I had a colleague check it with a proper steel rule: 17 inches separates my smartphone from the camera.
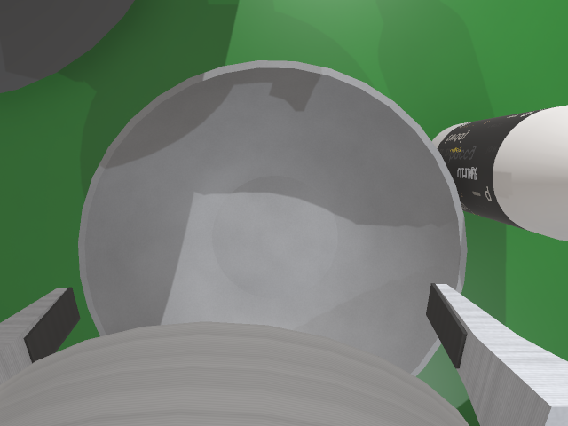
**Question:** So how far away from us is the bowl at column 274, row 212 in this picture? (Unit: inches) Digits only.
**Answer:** 9

